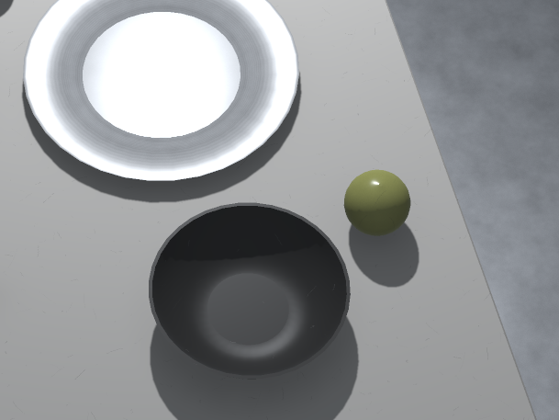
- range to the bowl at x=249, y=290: 1.3 m.
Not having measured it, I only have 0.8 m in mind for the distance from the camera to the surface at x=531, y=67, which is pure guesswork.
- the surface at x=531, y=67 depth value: 2.2 m.
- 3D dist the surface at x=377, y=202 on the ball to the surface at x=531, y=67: 1 m.
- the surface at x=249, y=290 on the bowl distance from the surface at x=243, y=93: 0.2 m.
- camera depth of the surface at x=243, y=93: 1.4 m.
